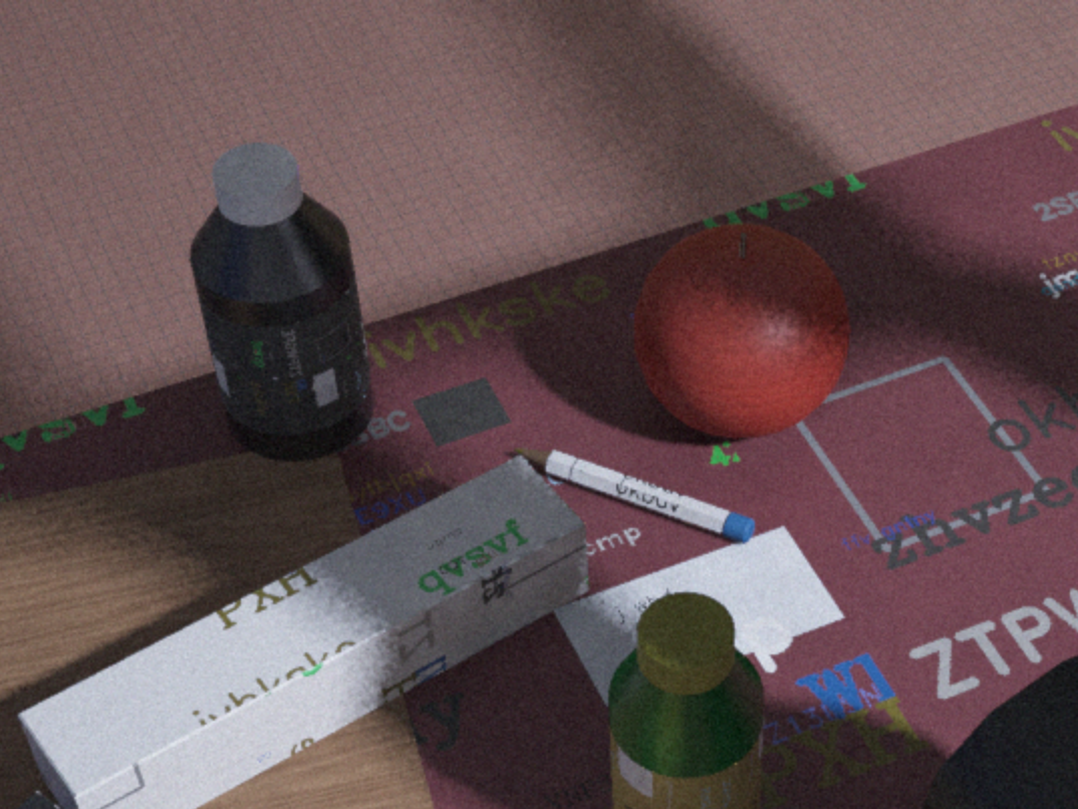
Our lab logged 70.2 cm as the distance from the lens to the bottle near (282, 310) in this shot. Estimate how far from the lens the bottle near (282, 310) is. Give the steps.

Distance from the camera = 70.2 cm (from the question)
No estimate is needed, so the answer is 70.2 cm.
